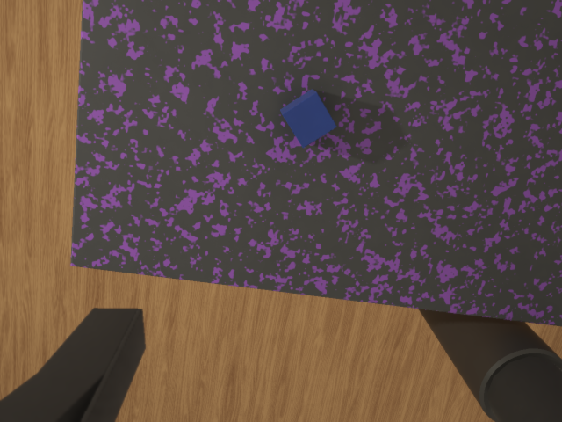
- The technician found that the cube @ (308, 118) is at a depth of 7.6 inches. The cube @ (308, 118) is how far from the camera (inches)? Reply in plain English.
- 7.6 inches from the camera.
